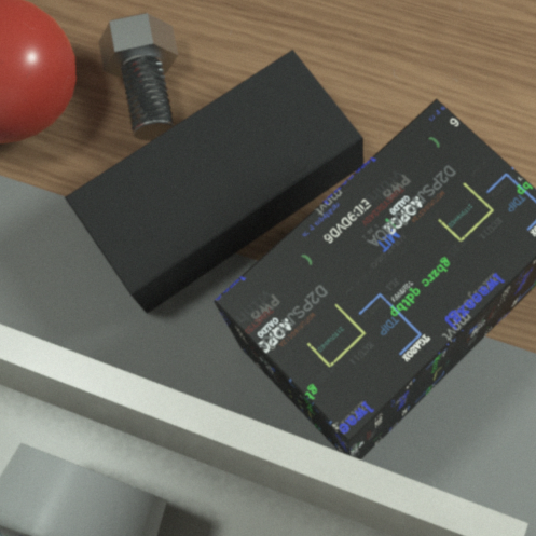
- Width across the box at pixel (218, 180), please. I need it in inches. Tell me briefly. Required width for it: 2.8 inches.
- 2.4 inches
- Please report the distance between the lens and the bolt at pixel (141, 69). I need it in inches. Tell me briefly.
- 19.4 inches.
